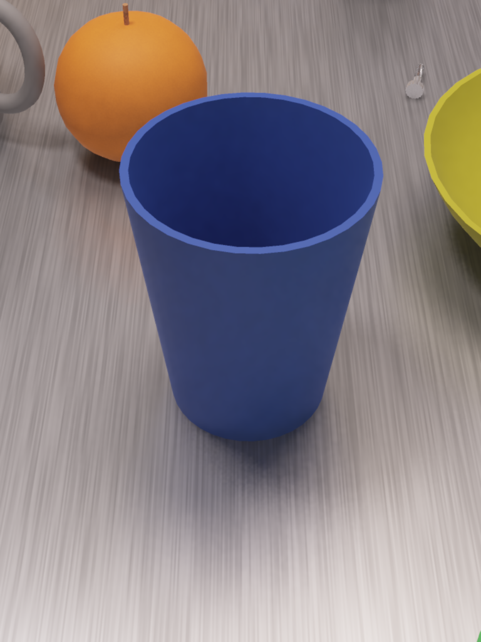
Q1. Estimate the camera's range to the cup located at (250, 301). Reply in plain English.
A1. I'd estimate 35.6 centimetres.

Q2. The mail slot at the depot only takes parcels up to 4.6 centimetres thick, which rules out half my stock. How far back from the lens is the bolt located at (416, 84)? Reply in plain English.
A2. 58.7 centimetres.

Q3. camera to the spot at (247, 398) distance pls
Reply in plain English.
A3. Close to 40.1 centimetres.

